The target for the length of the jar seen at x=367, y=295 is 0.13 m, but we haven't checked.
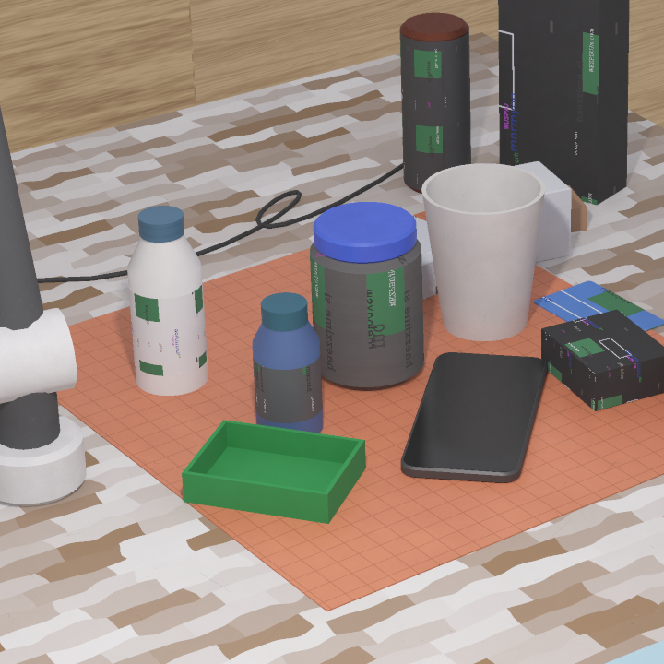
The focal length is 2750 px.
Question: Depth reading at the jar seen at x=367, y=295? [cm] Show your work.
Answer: Real size ≈ 12.6 cm
Edges: (364, 202), (369, 390)
Apparent size = √((369 − 364)² + (390 − 202)²) = 188 px
Depth = focal length × real size ÷ apparent size = 2750 × 12.6 ÷ 188 = 184.3 cm
